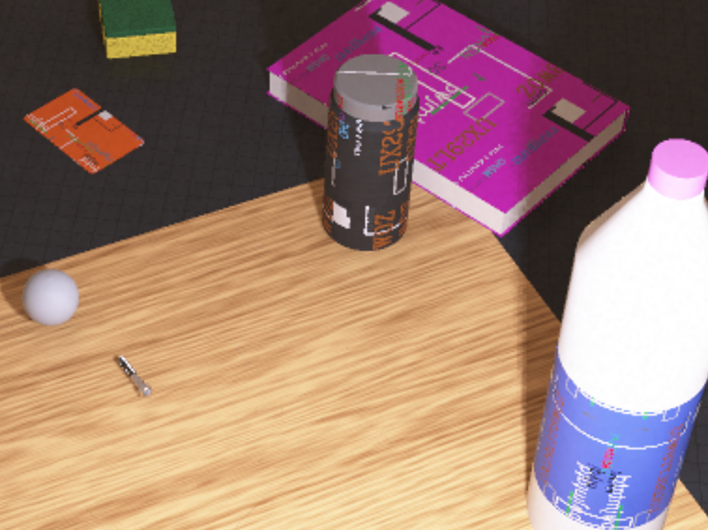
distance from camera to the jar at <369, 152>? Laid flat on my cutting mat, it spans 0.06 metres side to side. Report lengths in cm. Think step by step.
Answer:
Physical size ~ 6.0 cm (as stated)
Endpoints: (326, 150), (412, 155)
Size in the image = sqrt((412 - 326)**2 + (155 - 150)**2) = 86 px
Focal length ~ 1840 px
Distance from the camera = focal length * physical size / size in the image = 1840 * 6.0 / 86 = 128.4 cm
